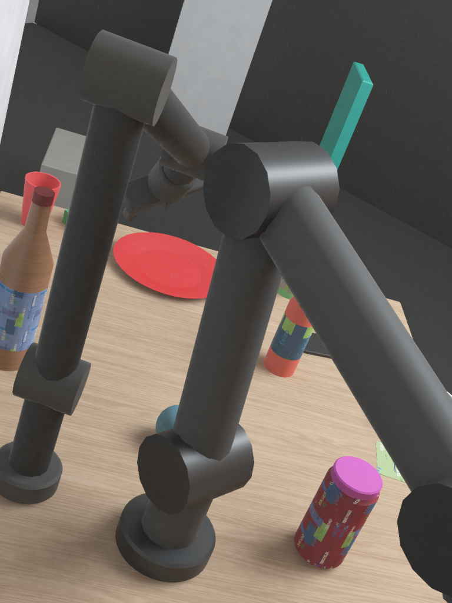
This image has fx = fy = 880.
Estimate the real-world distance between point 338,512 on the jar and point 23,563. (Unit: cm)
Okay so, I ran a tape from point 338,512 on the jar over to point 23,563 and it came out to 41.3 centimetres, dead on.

41.3

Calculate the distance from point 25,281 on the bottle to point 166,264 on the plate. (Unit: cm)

54.4

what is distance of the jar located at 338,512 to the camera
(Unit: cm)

118.5

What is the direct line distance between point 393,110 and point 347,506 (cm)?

385.2

